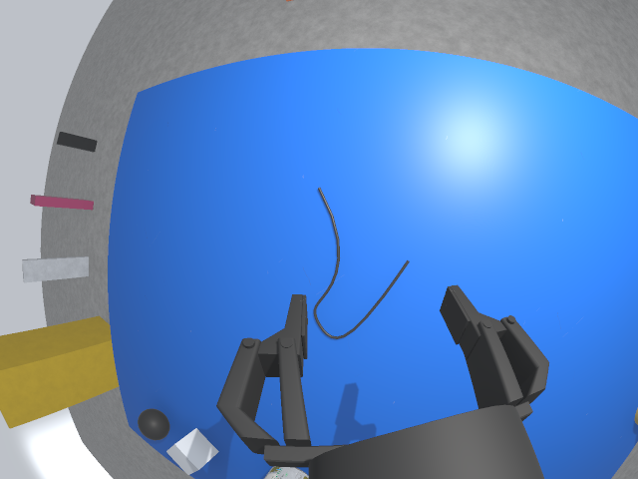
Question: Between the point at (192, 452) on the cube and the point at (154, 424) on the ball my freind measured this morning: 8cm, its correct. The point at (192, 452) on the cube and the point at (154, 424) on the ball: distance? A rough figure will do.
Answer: 8cm

